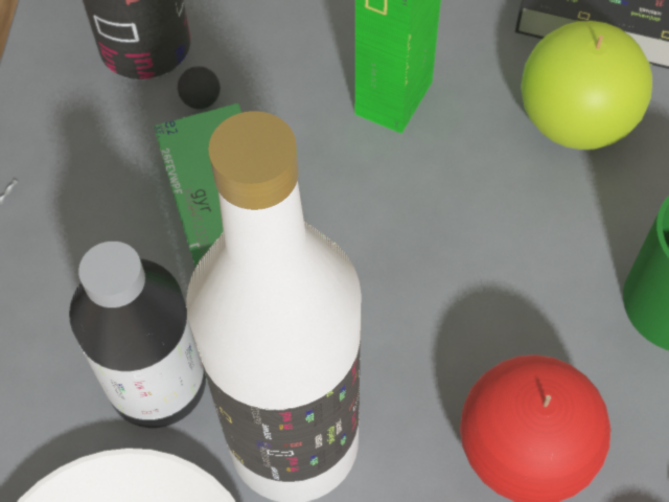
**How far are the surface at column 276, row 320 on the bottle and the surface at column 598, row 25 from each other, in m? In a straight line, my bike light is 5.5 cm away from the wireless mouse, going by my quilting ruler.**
0.362 meters

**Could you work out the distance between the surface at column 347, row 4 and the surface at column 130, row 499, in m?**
0.391 meters

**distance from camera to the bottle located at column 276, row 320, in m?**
0.431 meters

